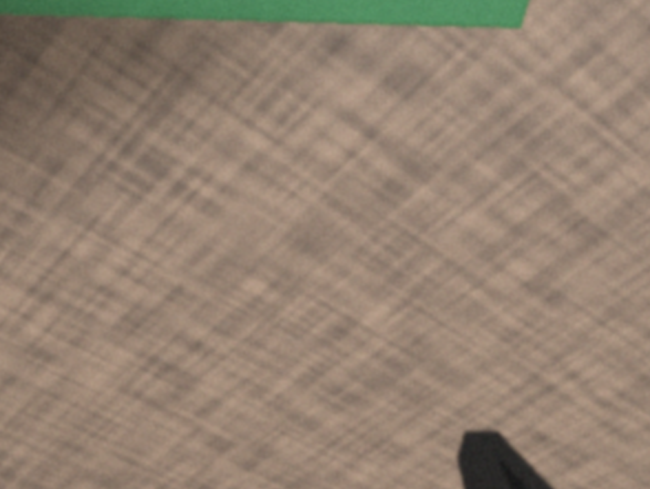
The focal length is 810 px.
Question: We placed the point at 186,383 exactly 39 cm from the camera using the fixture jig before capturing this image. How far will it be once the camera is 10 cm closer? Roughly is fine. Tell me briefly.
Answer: Going by the figure you gave, it's 29 cm.

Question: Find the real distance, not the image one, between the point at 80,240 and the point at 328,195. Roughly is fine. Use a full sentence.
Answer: As the crow flies, the point at 80,240 to the point at 328,195 is 10 cm.

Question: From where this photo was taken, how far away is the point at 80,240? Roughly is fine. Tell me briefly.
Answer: The depth at the point at 80,240 is 32 cm.

